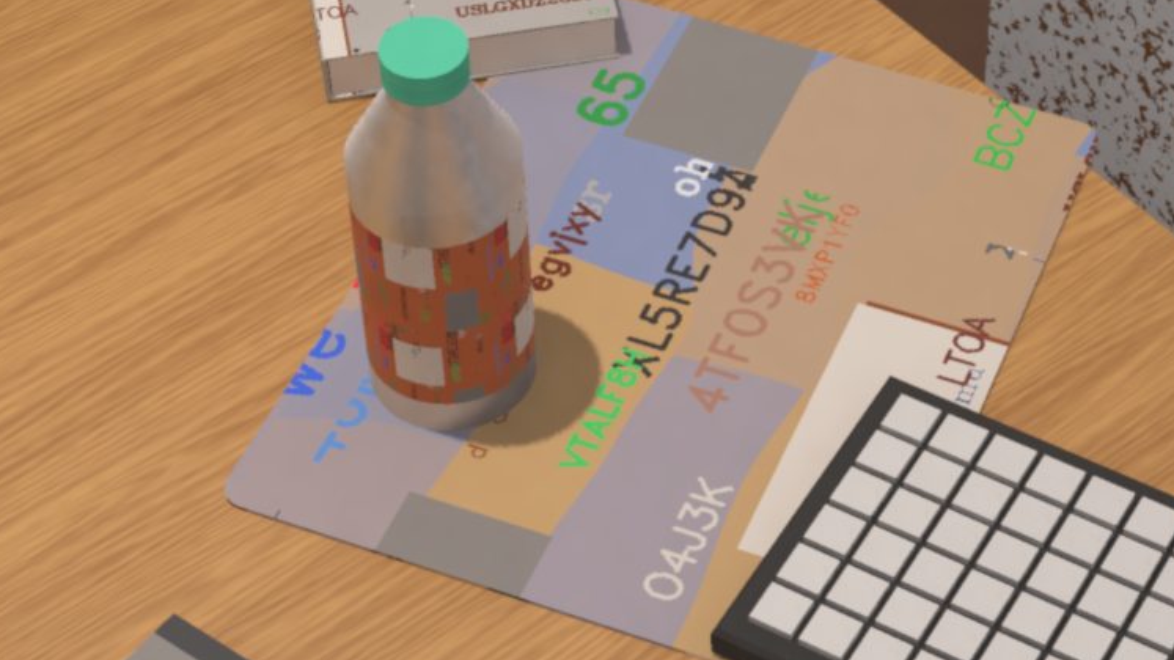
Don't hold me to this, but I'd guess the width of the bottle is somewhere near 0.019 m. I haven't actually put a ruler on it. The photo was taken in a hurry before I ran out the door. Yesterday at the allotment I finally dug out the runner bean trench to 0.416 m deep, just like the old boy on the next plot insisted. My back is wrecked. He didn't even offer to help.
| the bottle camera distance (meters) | 1.086 |
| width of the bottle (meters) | 0.06 |
